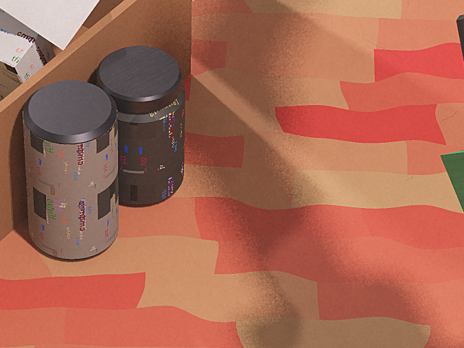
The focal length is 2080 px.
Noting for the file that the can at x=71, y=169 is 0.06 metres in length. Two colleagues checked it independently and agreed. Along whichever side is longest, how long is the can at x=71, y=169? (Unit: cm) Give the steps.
True span ≈ 6.0 cm, as given
Answer: 6.0 cm
